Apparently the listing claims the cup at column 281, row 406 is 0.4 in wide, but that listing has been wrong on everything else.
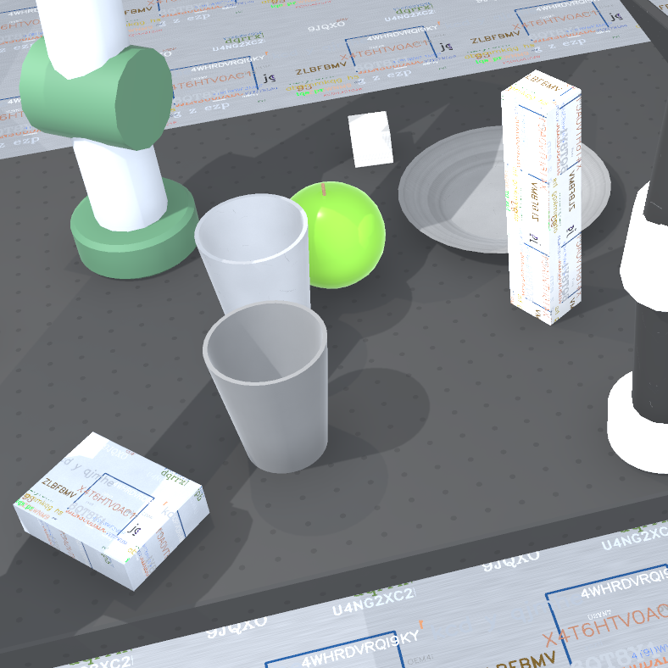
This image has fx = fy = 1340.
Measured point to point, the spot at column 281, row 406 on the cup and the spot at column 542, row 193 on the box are 9.1 in apart.
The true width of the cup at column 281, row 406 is 2.7 in.
